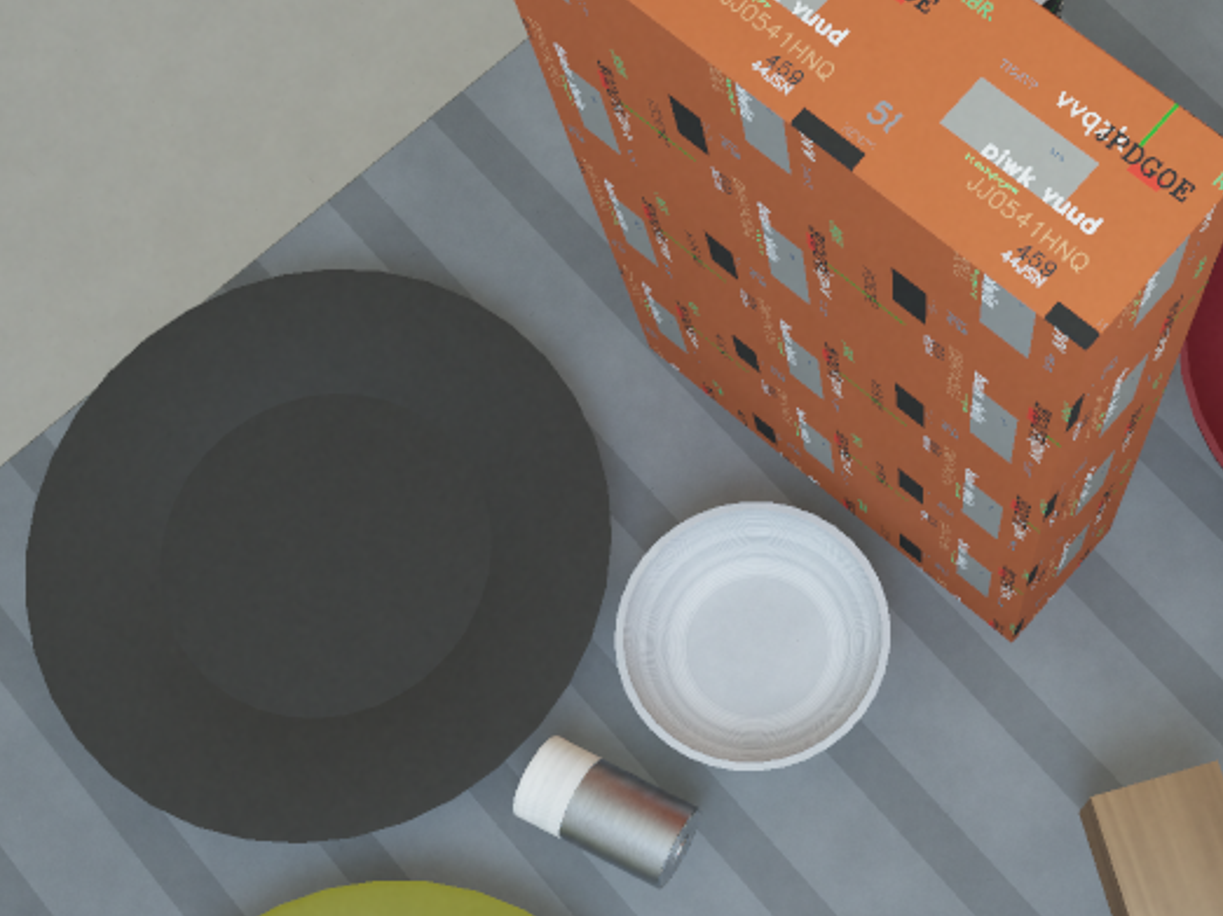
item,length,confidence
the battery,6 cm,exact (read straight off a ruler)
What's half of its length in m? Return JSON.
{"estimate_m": 0.03}
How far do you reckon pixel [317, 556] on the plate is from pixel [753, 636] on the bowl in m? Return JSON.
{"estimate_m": 0.165}
